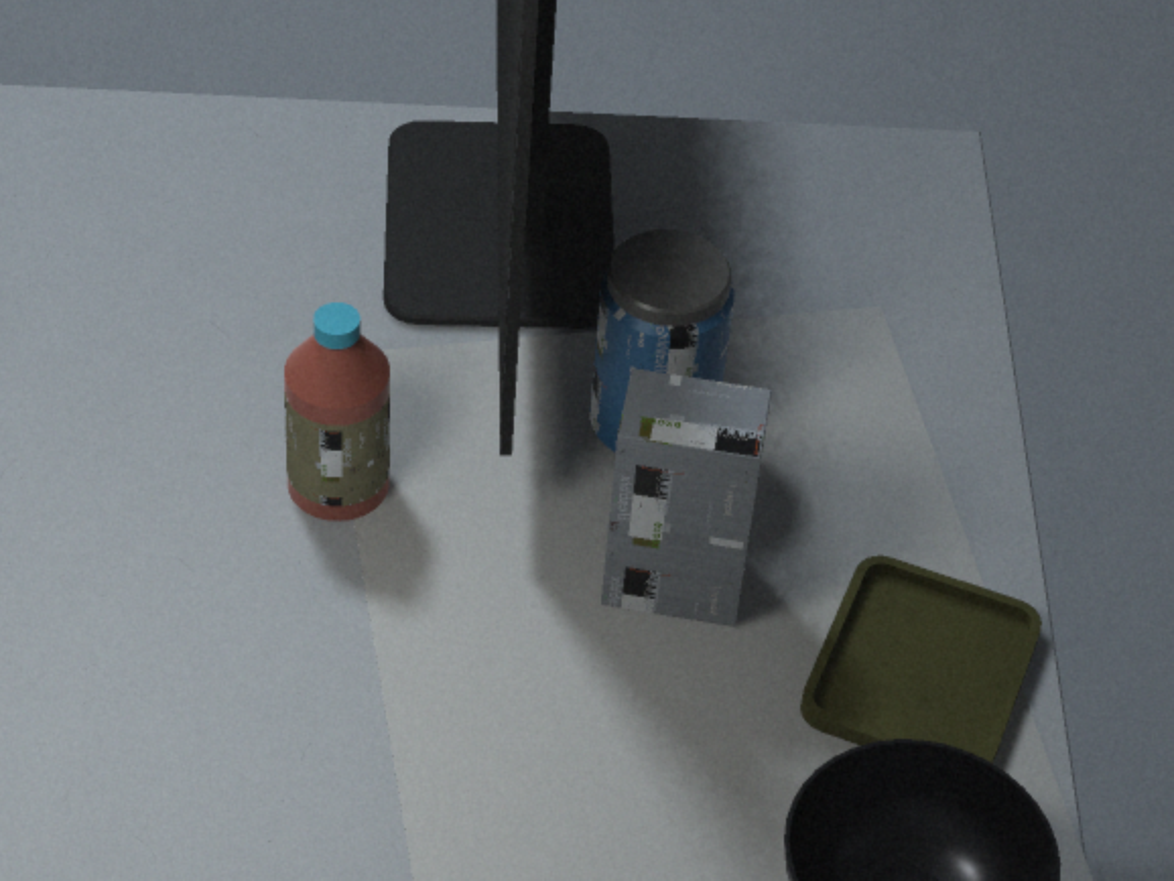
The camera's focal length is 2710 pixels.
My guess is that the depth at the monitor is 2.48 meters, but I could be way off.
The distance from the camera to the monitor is 2.05 meters.
